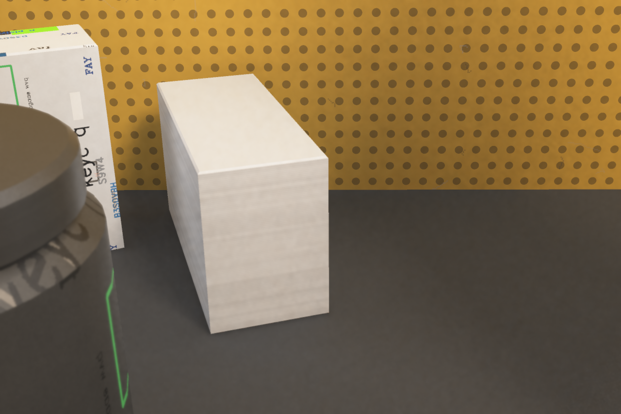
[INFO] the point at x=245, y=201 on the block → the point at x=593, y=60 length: 19.1 cm
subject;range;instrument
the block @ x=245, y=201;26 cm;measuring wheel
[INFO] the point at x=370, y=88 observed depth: 36.8 cm
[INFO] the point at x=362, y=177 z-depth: 38.7 cm
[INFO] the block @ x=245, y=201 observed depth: 26 cm
